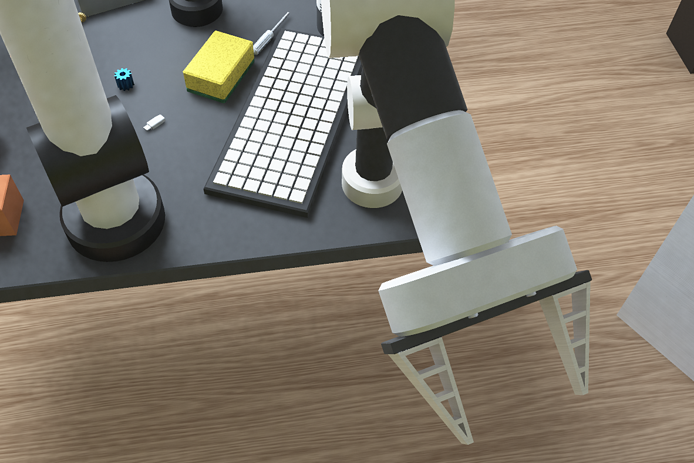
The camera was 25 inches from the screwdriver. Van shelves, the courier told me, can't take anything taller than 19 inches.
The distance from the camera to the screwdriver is 25 inches.
